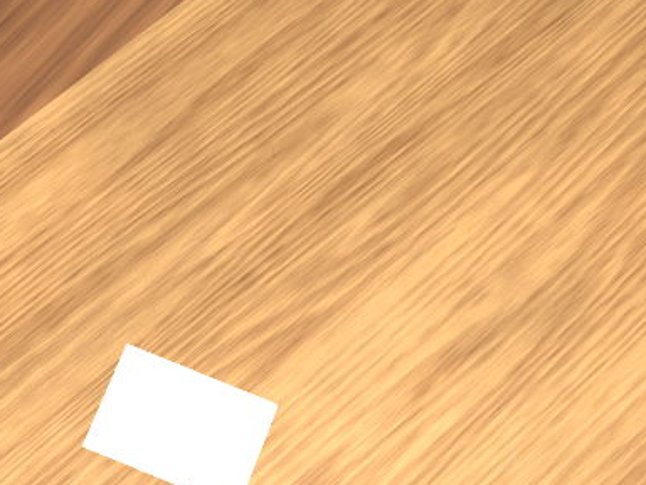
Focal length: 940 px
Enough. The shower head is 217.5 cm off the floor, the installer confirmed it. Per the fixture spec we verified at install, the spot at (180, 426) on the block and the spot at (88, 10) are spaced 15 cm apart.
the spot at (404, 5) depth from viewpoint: 32.6 cm
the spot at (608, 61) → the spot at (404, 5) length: 7.3 cm
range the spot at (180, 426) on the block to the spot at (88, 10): 15 cm
